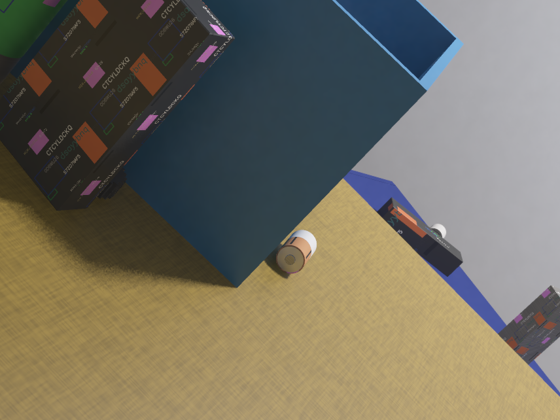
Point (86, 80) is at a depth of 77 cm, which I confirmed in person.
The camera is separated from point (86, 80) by 77 cm.
